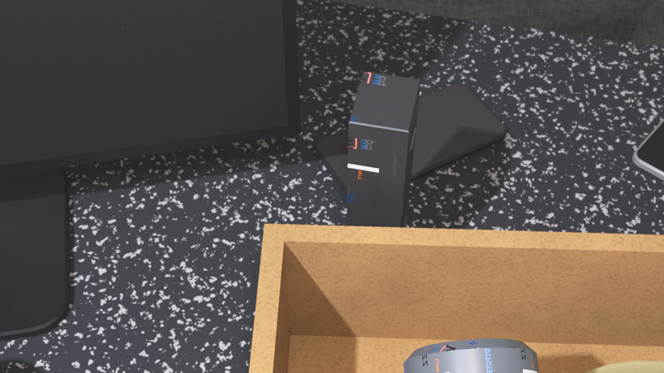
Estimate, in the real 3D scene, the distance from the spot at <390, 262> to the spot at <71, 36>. about 250 mm
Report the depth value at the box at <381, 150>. about 576 mm
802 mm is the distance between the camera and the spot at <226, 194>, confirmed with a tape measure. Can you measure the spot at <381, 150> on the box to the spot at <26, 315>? about 315 mm
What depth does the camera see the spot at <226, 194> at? 802 mm
